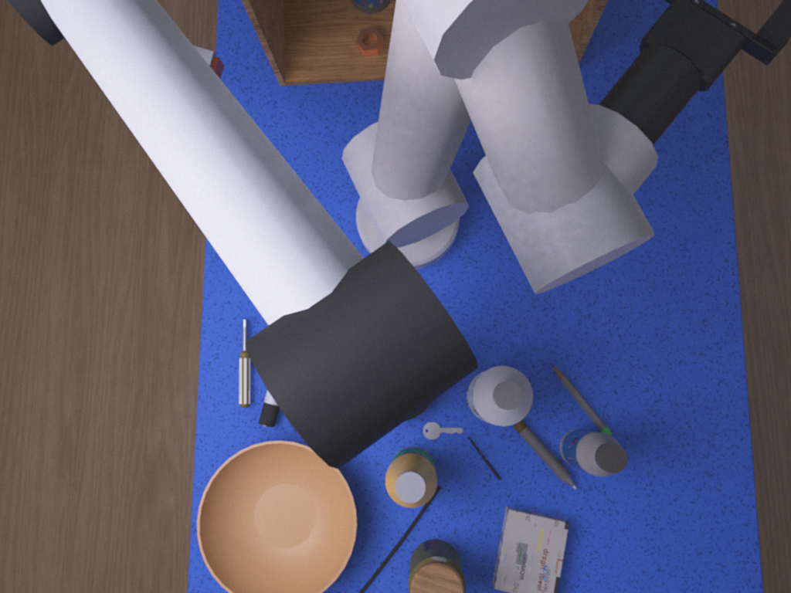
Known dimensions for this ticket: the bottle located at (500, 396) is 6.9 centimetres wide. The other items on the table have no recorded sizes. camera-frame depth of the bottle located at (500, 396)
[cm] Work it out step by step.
True size = 6.9 cm (from the question)
Edges: (472, 411), (528, 383)
Apparent size = √((528 - 472)² + (411 - 383)²) = 63 px
Focal length ≈ 660 px
Depth = focal length · true size / apparent size = 660 · 6.9 / 63 = 72.3 cm
